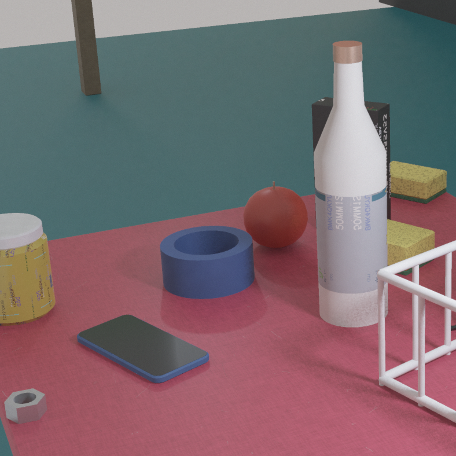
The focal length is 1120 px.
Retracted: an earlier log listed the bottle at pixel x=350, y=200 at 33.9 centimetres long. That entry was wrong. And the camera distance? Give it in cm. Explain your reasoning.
Actual size ≈ 30.6 cm
Edges: (346, 40), (355, 327)
Size in the image = sqrt((355 - 346)^2 + (327 - 40)^2) = 287 px
Depth = focal length * actual size / size in the image = 1120 * 30.6 / 287 = 119.4 cm
